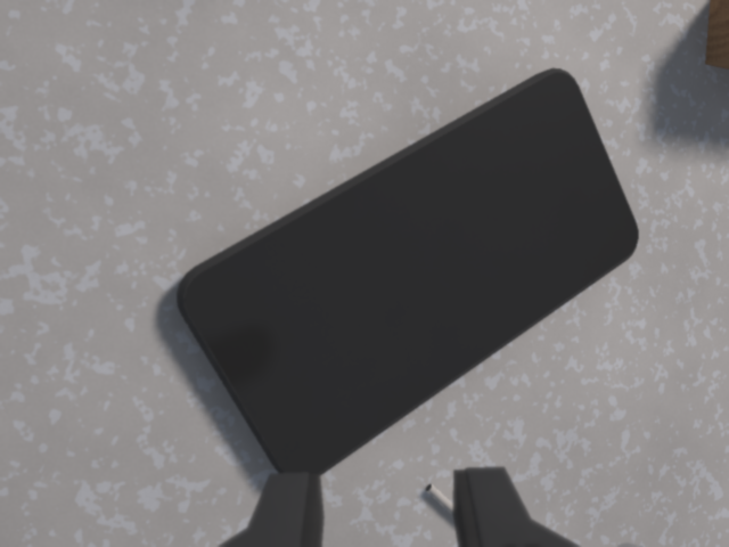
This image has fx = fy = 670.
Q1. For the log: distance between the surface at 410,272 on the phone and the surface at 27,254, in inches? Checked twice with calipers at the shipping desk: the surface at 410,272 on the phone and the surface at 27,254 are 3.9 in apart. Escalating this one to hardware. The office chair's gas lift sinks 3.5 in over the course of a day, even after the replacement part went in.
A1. 3.9 in.

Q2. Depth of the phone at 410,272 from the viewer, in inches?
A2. Approx. 7.5 in.

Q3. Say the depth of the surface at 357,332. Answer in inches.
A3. Approx. 7.3 in.

